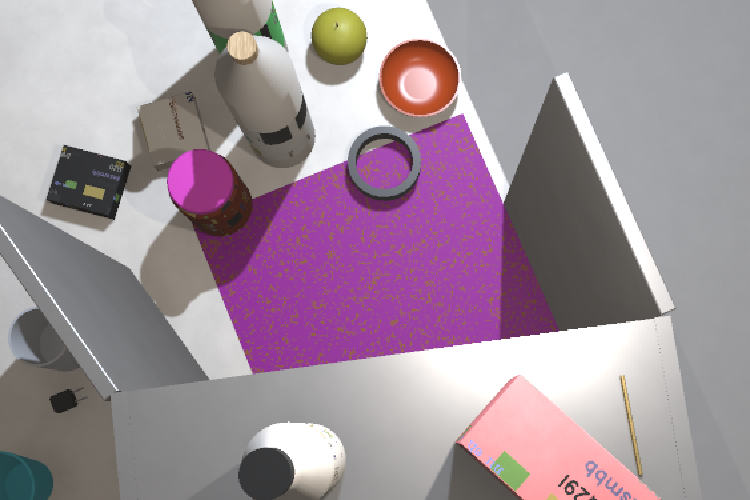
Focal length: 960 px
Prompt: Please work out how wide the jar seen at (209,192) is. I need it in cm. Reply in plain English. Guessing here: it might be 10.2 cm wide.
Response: Somewhere near 7.9 cm.

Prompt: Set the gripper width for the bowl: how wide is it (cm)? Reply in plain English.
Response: I'd put it at 10.8 cm.

